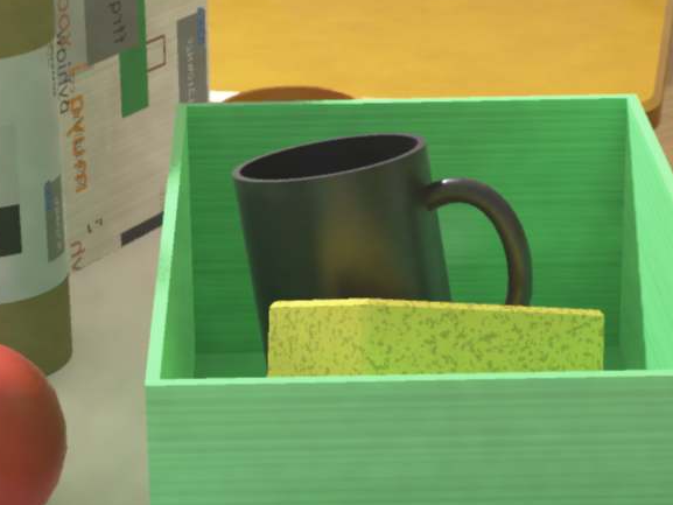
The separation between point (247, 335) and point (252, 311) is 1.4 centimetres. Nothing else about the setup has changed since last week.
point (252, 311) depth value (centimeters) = 135.1
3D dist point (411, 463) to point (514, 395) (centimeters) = 5
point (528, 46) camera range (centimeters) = 254.9
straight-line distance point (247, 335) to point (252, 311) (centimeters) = 1.4
